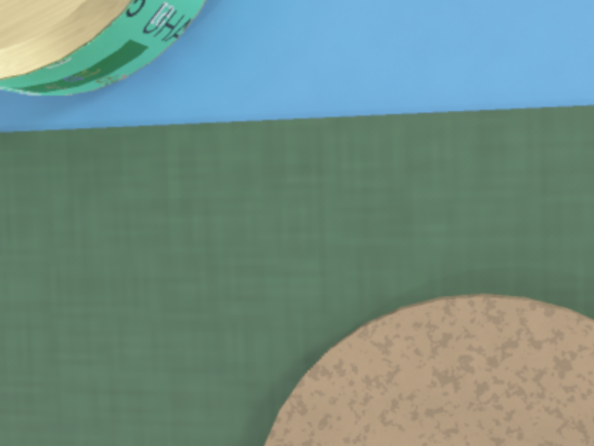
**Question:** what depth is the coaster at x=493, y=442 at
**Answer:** 0.149 m

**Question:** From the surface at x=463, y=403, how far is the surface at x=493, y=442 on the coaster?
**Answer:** 0.01 m

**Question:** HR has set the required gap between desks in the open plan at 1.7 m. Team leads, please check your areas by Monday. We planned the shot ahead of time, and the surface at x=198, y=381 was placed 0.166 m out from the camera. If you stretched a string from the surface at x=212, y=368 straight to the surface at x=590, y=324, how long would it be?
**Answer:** 0.08 m

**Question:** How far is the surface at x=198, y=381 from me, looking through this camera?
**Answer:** 0.166 m

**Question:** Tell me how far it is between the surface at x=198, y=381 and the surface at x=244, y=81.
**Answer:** 0.067 m

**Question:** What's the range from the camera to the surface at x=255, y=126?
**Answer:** 0.159 m

